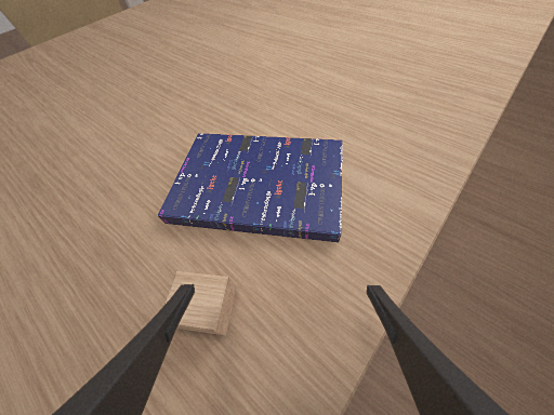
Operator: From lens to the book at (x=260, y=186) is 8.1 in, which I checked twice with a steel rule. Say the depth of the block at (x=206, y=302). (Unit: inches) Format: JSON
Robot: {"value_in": 5.7}
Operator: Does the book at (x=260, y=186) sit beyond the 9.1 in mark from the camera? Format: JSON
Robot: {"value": false}
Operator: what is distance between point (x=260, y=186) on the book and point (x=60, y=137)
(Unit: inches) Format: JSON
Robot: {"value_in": 10.7}
